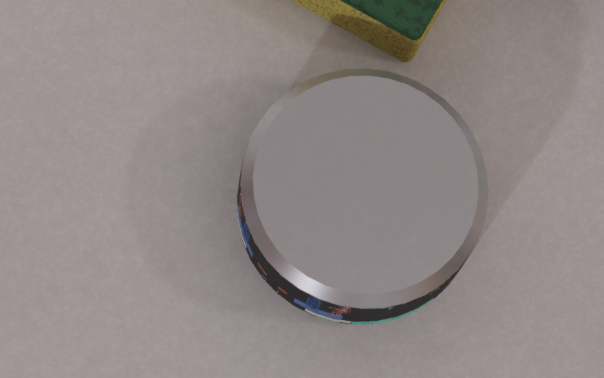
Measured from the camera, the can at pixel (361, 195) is 69 centimeters away.
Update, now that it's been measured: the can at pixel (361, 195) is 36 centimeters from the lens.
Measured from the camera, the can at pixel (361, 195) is 36 centimeters away.
